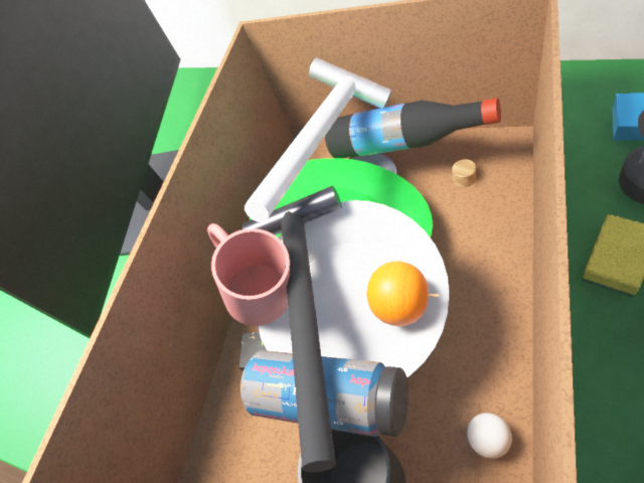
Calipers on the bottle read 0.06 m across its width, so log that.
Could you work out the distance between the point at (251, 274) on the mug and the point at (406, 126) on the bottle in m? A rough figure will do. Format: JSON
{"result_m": 0.29}

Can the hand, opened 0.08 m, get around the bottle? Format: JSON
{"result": true}

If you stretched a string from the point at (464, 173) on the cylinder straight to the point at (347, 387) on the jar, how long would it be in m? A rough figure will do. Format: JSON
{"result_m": 0.39}

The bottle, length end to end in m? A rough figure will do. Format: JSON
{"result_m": 0.24}

